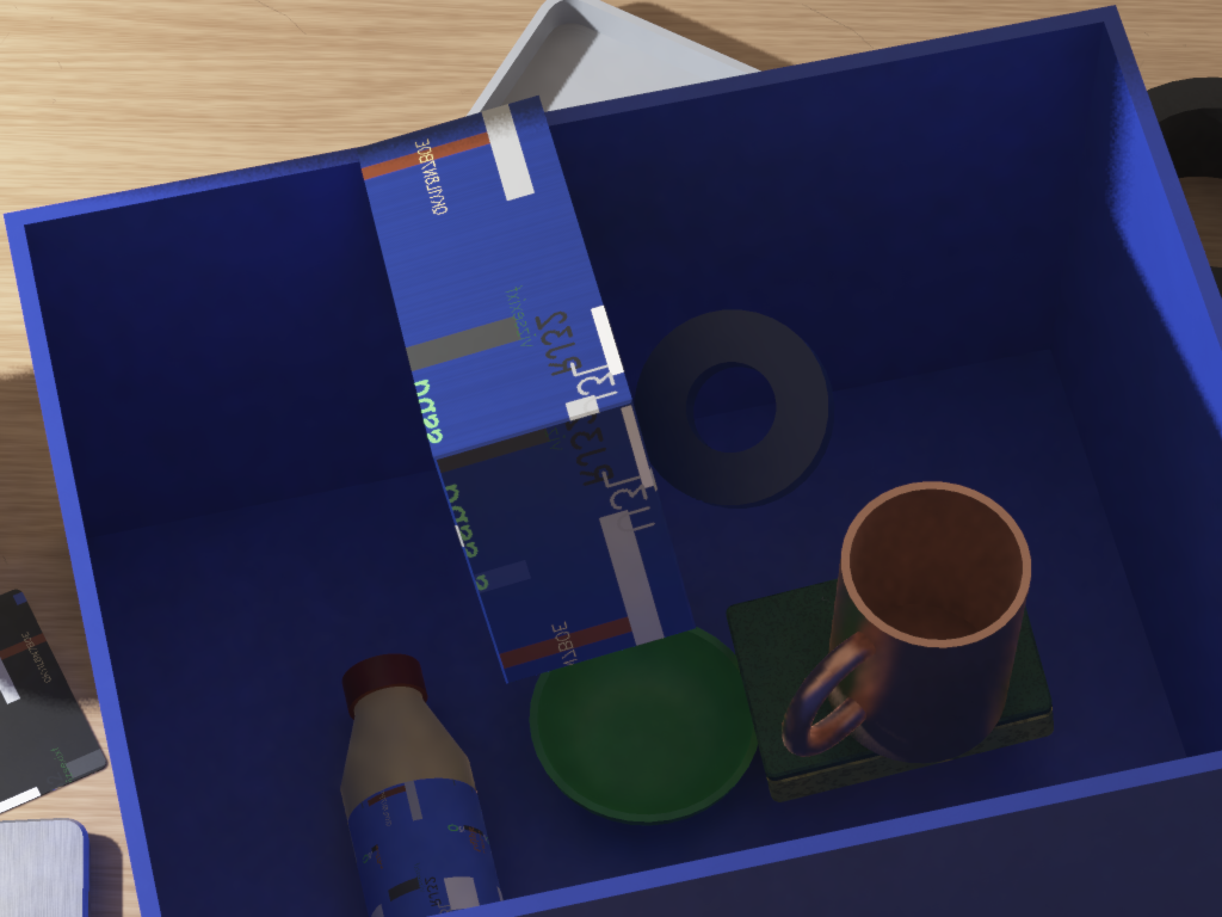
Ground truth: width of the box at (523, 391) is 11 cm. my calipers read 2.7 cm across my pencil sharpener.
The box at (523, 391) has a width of 11 cm.
